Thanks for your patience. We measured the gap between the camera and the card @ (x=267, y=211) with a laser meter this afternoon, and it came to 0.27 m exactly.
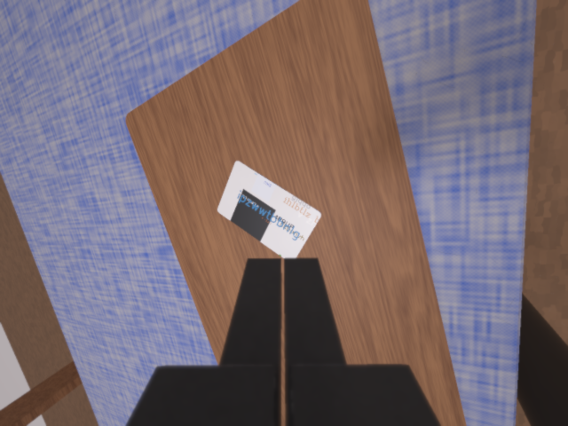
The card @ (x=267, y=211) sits 0.27 m from the camera.
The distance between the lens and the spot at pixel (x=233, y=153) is 0.27 m.
